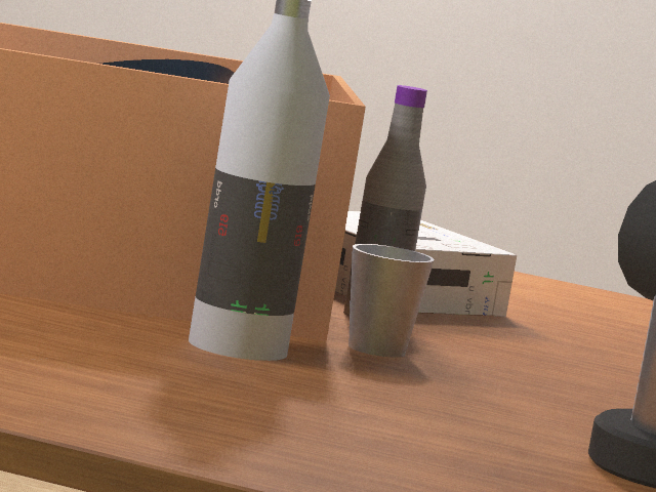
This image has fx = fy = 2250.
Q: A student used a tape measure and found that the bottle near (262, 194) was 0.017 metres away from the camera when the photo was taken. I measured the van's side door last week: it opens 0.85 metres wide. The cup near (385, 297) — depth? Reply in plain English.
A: That's 2.04 metres.
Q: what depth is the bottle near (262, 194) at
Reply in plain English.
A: Roughly 1.92 metres. The 0.017 metres figure must have the wrong number or unit.
